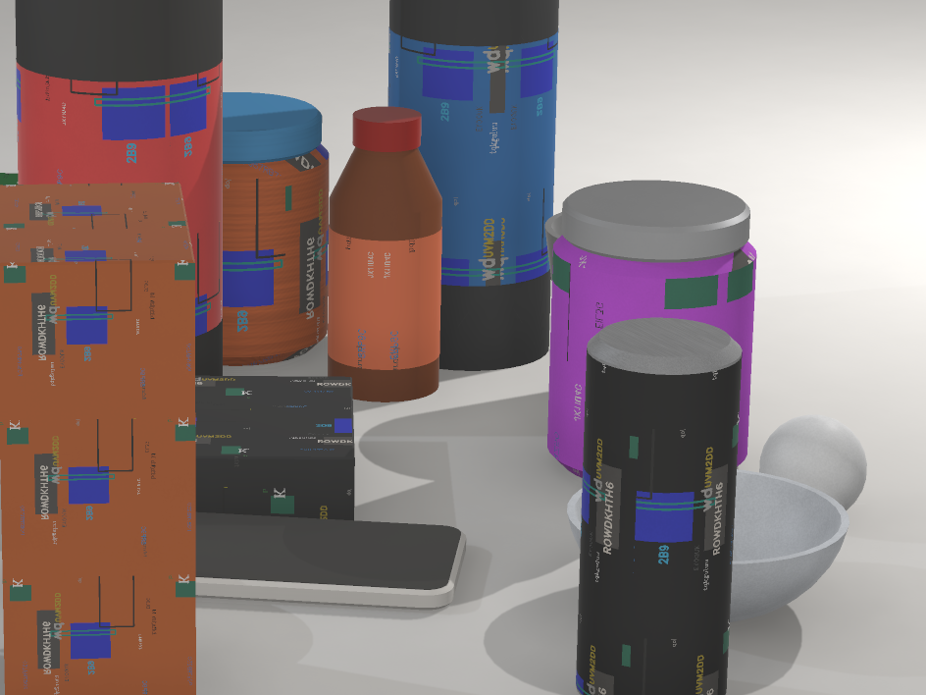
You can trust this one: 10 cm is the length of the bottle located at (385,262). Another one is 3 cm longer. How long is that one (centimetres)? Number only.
13
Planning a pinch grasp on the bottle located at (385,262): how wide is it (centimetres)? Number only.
4
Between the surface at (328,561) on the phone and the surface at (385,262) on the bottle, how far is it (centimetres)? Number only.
17
